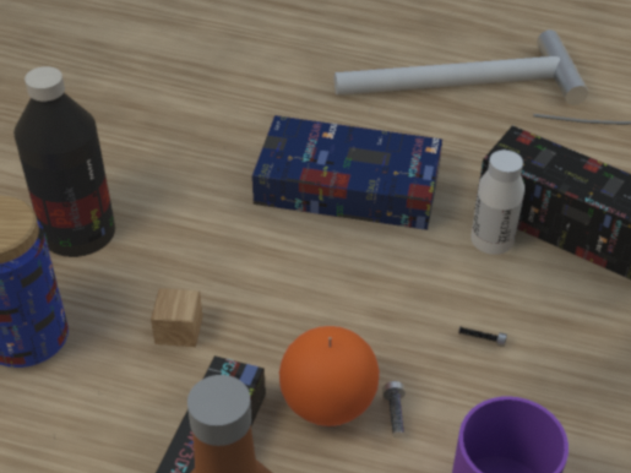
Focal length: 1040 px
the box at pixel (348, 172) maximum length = 6.9 inches
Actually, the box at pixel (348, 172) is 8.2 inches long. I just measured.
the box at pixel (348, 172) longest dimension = 8.2 inches
